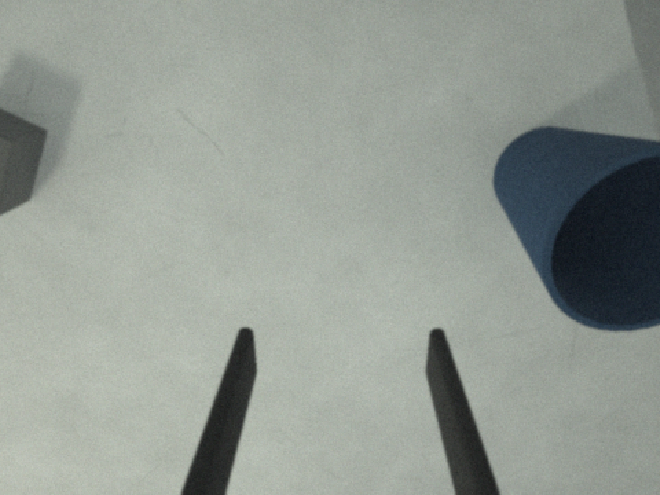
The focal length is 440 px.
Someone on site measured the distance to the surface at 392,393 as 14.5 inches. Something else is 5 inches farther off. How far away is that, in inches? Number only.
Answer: 19.5
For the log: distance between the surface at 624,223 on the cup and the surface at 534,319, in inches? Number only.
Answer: 4.5
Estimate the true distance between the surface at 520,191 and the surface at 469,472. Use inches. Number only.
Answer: 6.2
